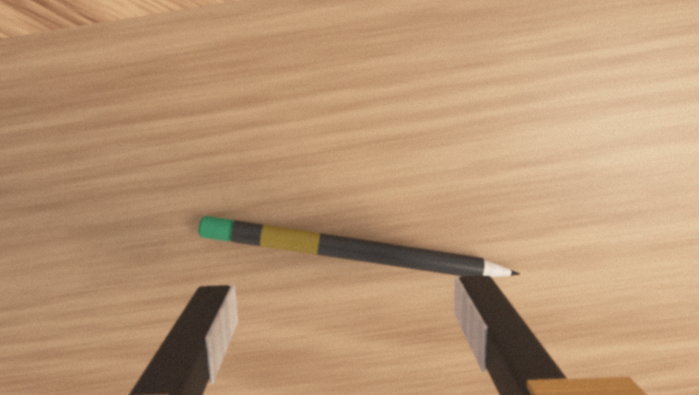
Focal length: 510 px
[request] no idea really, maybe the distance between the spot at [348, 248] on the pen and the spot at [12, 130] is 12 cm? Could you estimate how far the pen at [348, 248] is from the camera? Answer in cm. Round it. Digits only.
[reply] 19
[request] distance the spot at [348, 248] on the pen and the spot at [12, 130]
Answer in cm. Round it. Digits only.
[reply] 13
